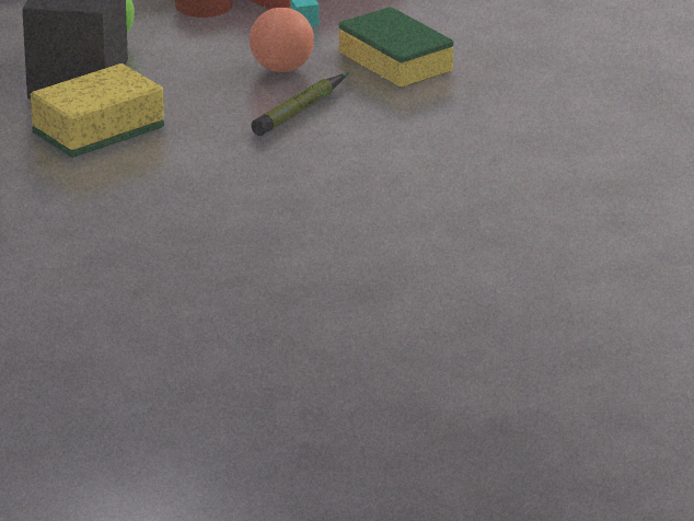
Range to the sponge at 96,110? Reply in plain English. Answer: 7.4 feet.
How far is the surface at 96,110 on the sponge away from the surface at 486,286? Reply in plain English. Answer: Approximately 1.3 feet.
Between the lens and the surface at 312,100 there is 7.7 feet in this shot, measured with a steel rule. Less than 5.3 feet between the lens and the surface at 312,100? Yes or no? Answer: No.
